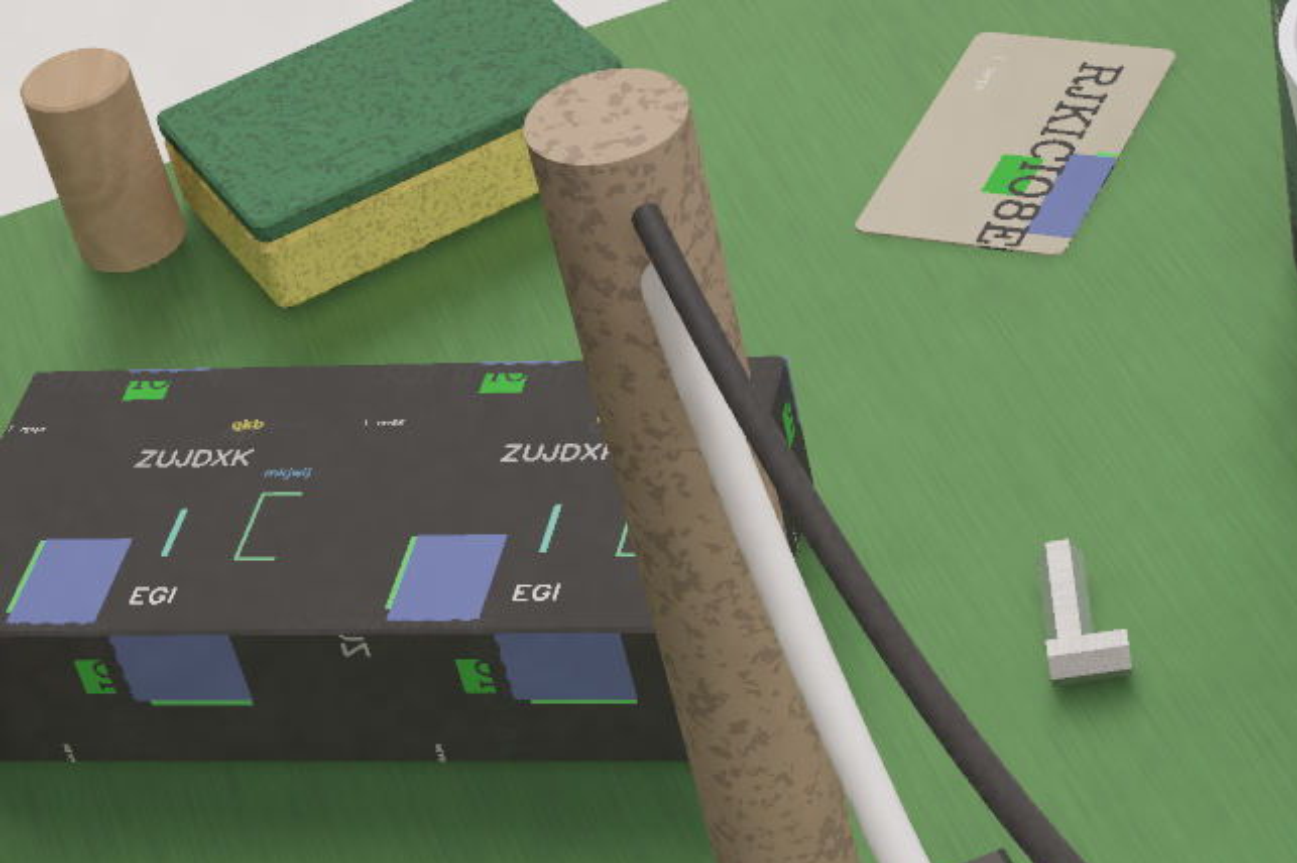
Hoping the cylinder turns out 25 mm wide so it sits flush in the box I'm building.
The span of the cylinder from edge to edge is 27 mm.
